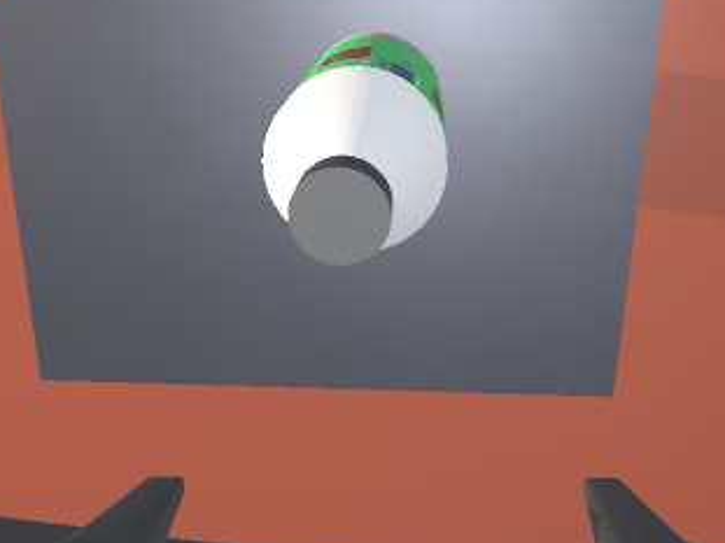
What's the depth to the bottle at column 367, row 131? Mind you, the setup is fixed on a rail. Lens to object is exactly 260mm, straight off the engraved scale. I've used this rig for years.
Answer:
260mm.
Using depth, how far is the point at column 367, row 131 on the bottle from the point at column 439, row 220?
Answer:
174mm.
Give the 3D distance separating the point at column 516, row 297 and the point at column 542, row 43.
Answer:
137mm.
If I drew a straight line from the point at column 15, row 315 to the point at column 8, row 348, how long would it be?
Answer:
22mm.
